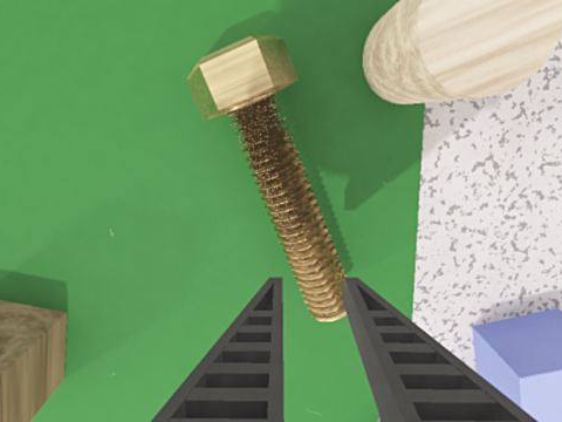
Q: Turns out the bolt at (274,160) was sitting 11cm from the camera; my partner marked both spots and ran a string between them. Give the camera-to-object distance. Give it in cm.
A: 11
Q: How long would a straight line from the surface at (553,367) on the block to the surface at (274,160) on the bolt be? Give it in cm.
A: 13.5
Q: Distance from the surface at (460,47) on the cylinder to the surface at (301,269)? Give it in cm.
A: 8.4
